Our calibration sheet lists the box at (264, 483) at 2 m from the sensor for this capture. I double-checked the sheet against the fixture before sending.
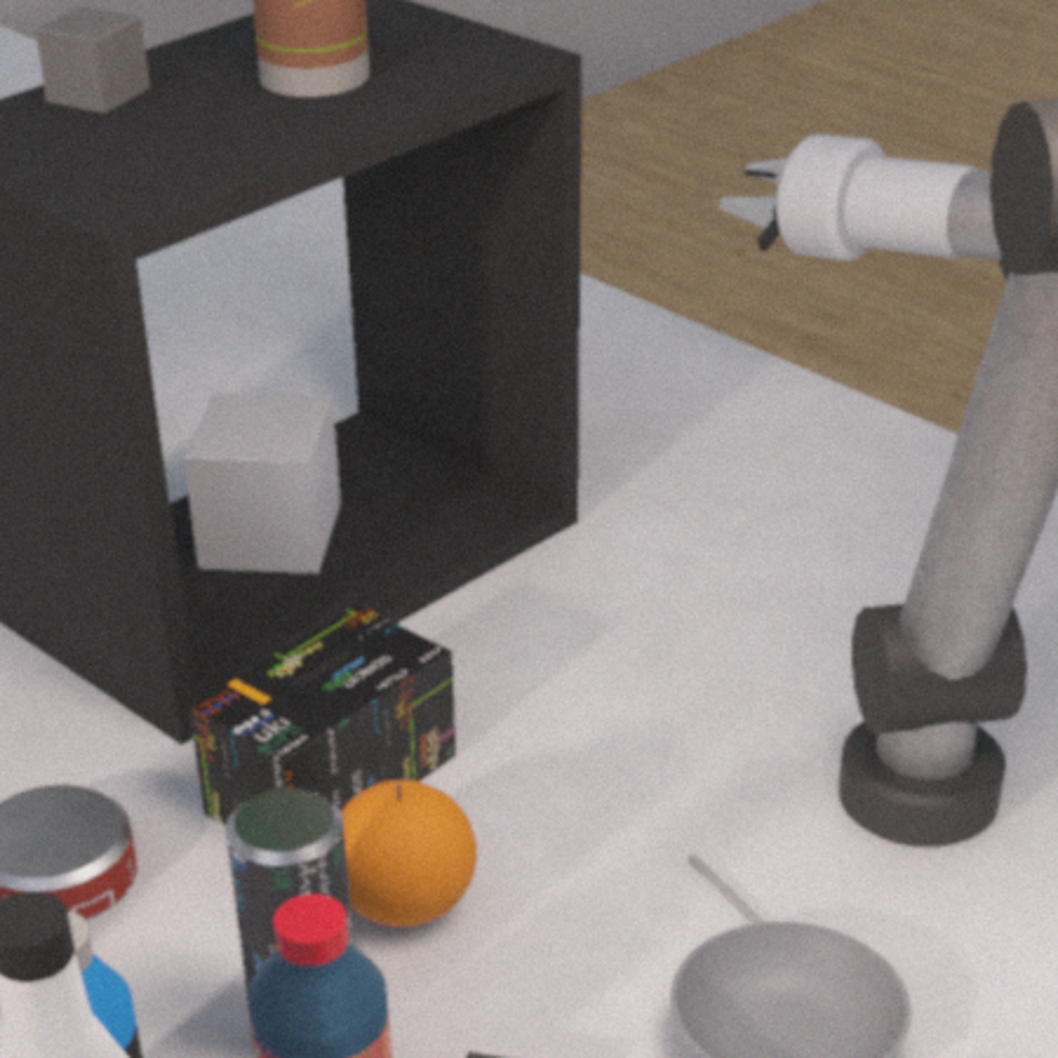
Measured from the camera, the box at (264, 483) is 2 m away.
